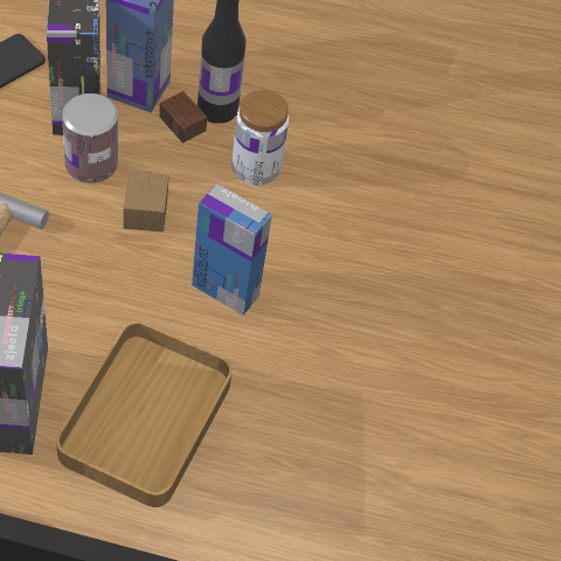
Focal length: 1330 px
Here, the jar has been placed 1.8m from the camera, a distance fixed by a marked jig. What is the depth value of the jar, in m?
1.8m.
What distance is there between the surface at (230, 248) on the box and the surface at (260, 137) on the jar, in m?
Roughly 0.2m.
